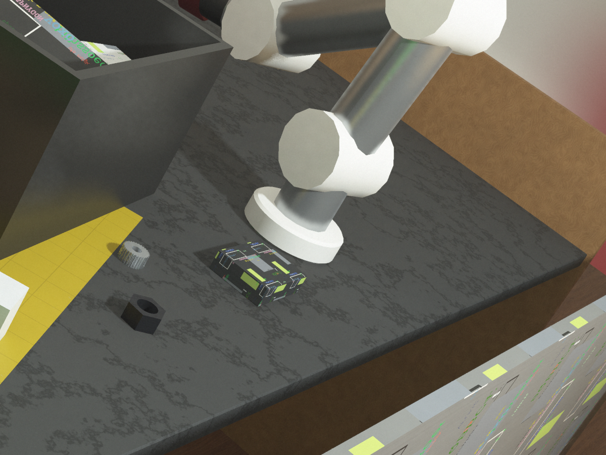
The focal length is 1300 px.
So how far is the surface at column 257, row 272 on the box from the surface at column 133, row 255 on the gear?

around 0.6 ft

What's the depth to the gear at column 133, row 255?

around 4.8 ft

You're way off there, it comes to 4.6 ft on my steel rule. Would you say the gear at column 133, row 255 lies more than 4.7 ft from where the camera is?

no

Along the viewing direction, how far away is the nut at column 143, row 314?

around 4.2 ft

